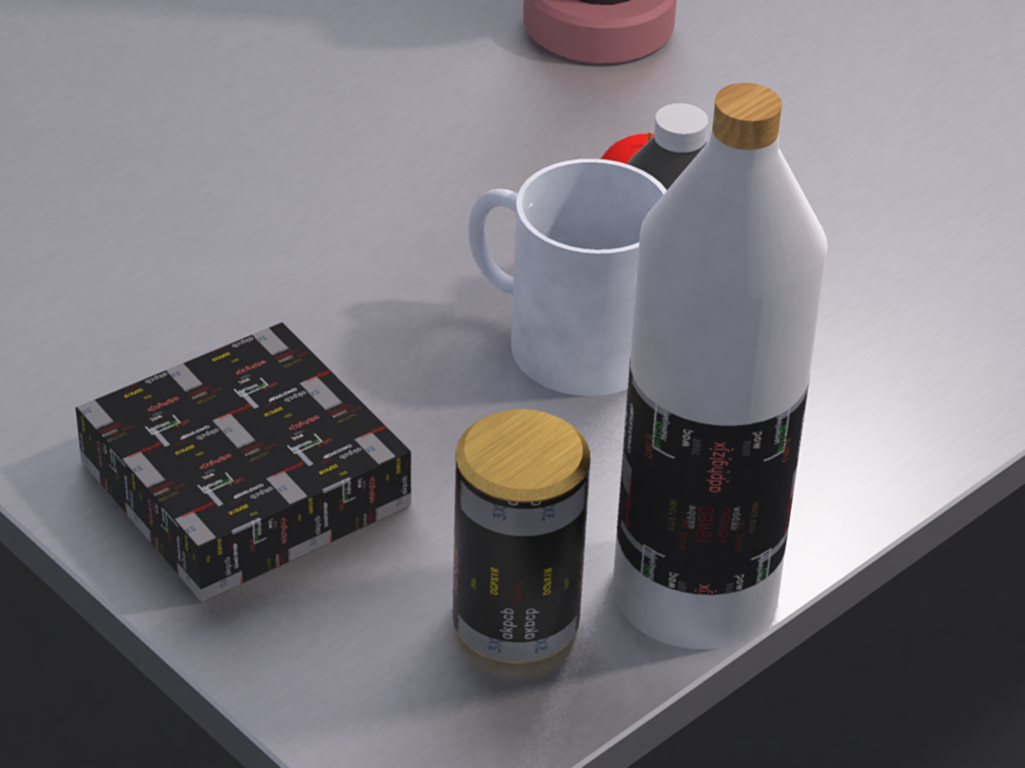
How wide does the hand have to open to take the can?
0.06 m
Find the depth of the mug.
1.42 m
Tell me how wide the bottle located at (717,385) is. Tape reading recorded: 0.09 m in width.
0.09 m
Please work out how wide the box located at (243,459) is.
0.15 m
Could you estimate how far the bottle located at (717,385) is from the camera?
1.27 m
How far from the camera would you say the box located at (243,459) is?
1.43 m
